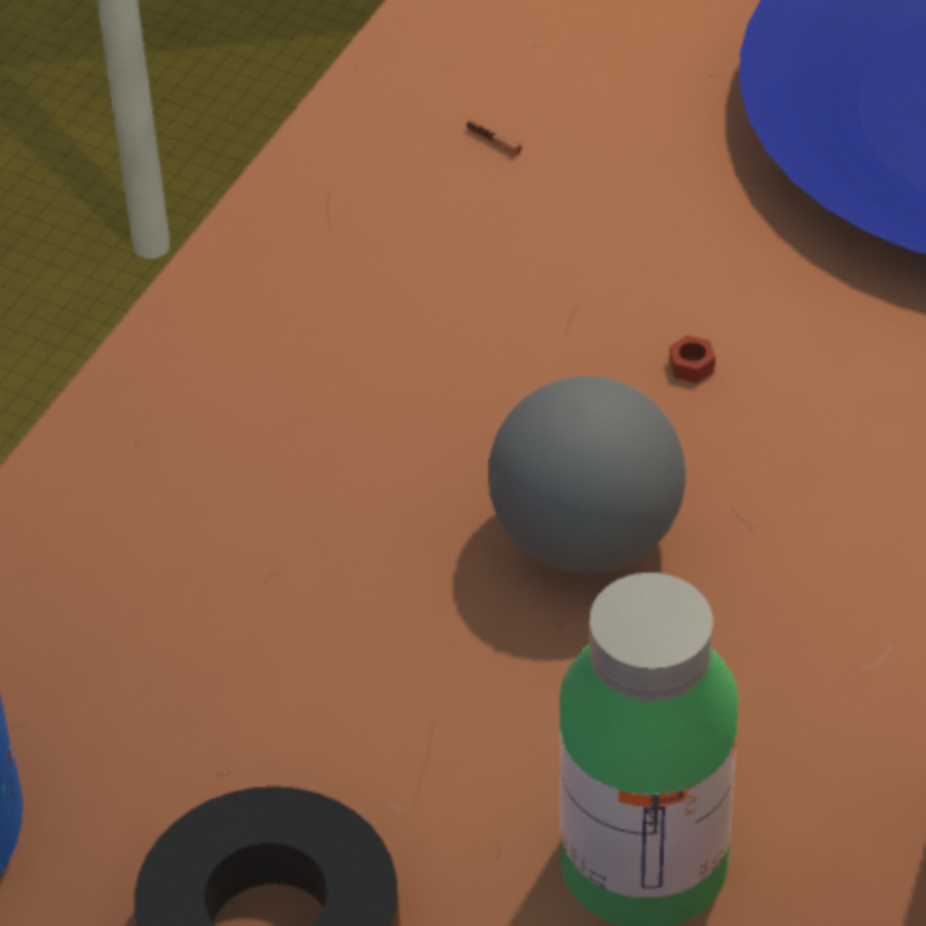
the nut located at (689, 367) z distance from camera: 0.942 meters
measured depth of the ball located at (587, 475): 0.856 meters
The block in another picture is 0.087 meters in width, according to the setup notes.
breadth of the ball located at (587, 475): 0.055 meters
